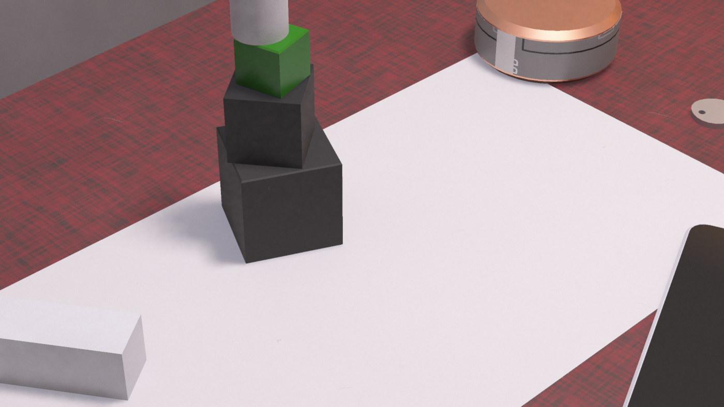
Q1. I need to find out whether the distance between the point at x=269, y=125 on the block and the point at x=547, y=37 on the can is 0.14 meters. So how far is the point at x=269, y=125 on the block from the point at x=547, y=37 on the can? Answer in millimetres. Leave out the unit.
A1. 215

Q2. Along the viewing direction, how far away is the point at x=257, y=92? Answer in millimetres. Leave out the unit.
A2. 640

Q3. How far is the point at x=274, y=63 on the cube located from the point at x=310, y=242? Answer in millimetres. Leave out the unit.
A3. 99

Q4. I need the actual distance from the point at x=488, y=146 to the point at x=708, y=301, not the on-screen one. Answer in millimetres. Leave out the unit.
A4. 165

